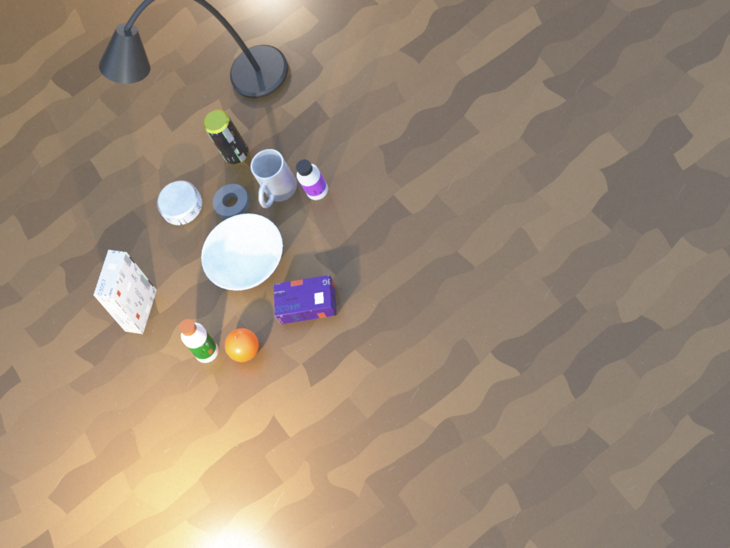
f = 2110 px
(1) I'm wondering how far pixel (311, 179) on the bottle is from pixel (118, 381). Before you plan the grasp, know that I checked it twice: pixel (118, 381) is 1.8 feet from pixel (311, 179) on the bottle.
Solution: 1.8 feet
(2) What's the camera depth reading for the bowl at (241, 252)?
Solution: 13.8 feet
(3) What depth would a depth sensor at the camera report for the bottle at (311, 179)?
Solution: 13.6 feet
